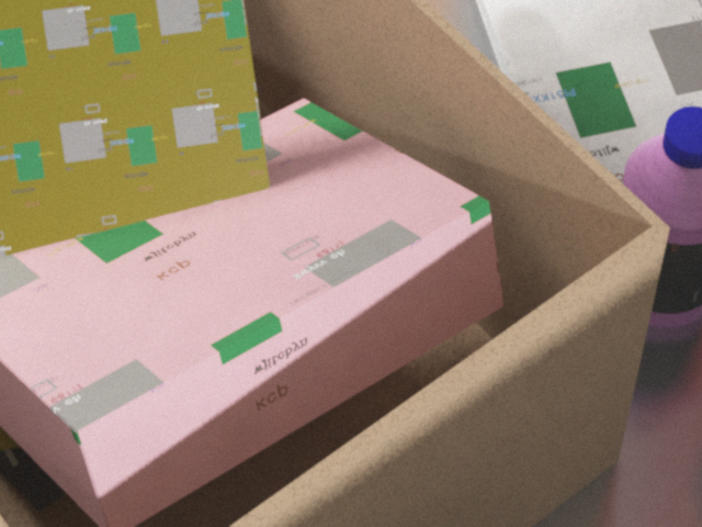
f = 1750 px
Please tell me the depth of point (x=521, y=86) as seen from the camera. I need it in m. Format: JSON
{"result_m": 1.05}
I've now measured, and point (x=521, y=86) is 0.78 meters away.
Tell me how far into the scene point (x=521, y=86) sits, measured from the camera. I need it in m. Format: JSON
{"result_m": 0.78}
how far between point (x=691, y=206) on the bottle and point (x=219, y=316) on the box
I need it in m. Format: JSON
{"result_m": 0.2}
